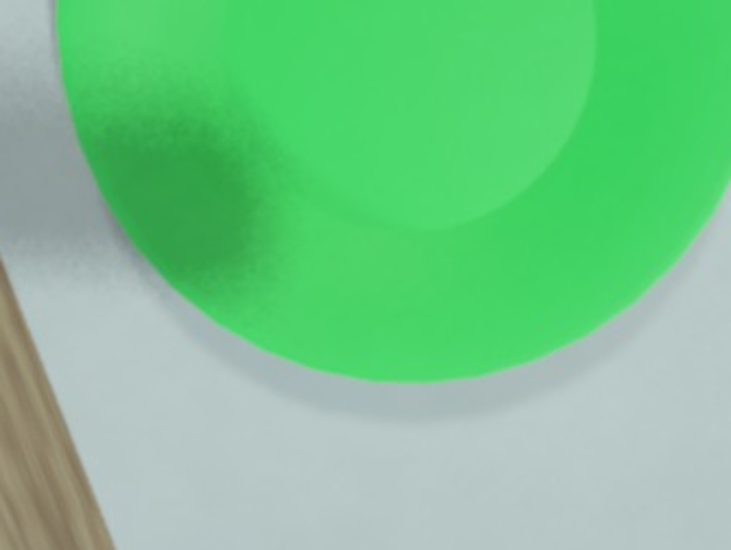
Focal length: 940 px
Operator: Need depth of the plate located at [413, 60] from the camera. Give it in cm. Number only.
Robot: 22.2
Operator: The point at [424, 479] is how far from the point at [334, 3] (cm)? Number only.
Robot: 12.7
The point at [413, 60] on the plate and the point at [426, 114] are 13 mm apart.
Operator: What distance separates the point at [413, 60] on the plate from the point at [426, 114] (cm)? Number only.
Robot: 1.3
